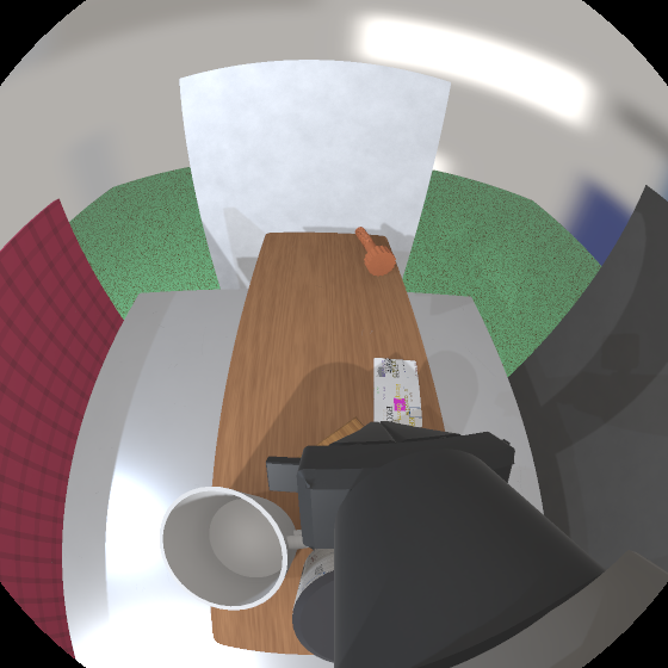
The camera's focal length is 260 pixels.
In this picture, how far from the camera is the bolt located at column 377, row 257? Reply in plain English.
Roughly 0.377 meters.
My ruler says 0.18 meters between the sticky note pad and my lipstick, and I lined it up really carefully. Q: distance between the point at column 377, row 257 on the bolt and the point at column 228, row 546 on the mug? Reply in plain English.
~0.408 meters
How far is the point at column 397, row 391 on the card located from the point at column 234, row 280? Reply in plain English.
I get 0.682 meters.
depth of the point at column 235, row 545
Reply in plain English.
Maybe 0.165 meters.
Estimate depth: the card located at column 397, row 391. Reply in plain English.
Estimated at 0.281 meters.
